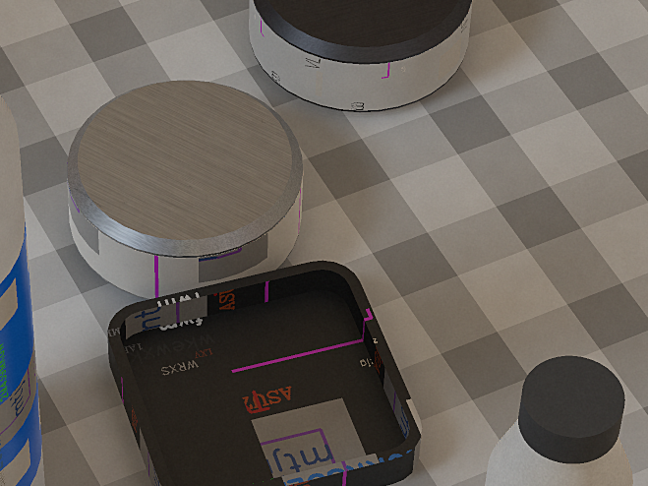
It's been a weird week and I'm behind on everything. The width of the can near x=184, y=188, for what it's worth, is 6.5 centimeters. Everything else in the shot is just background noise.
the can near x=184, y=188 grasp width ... 6.5 centimeters
